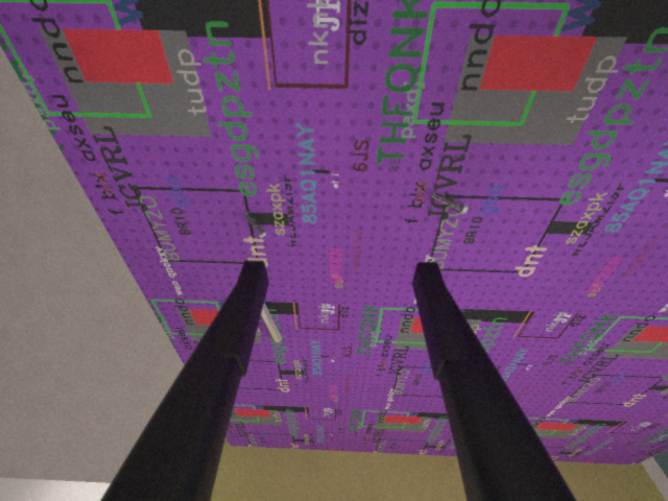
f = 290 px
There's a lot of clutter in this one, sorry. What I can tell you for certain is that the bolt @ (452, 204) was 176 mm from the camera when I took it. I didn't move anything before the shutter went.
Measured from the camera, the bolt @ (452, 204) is 176 mm away.
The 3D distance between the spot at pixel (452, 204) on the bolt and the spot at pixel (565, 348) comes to 204 mm.
